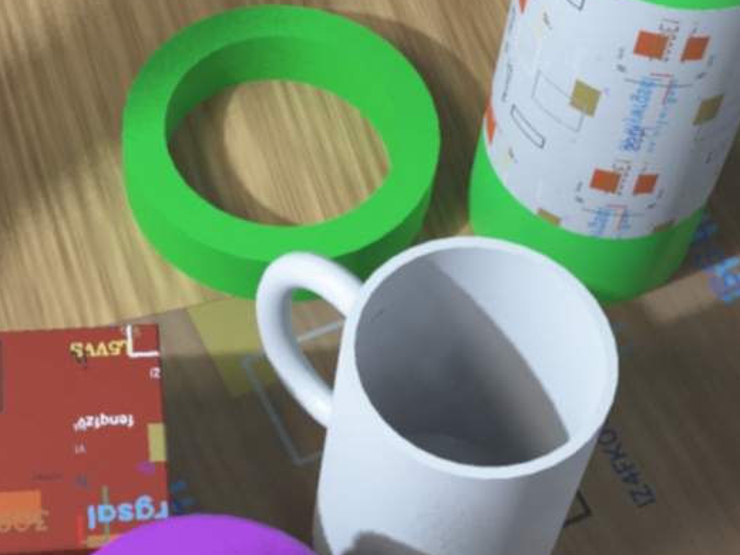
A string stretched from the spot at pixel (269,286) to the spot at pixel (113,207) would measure 11.5 cm.
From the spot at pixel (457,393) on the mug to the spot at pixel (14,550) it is 14.8 cm.
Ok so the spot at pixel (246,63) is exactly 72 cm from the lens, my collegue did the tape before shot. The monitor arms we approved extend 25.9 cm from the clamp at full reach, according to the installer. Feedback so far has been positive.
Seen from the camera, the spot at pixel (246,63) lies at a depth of 72 cm.
